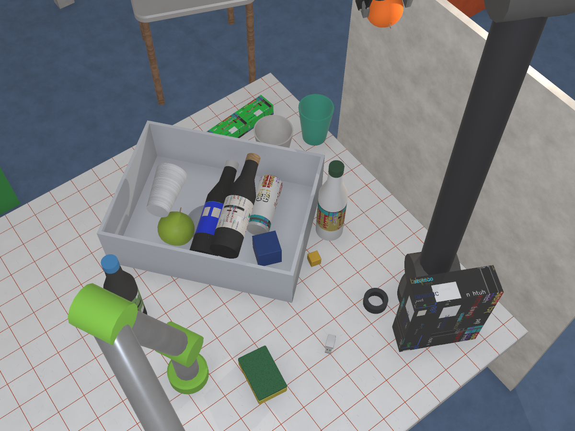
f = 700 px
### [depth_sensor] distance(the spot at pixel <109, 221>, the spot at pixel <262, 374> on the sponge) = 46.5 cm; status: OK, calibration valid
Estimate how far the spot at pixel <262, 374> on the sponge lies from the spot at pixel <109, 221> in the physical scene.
46.5 cm

